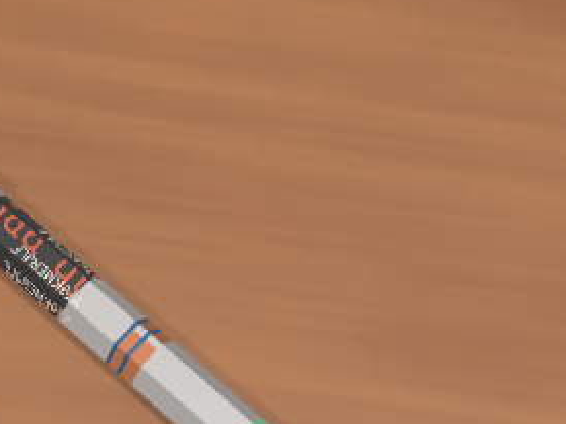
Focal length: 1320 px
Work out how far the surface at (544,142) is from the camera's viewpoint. around 22.2 centimetres
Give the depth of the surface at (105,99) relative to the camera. around 21.9 centimetres
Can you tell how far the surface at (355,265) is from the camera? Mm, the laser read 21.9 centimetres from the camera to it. 21.9 centimetres
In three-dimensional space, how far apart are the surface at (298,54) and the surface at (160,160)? around 3.1 centimetres
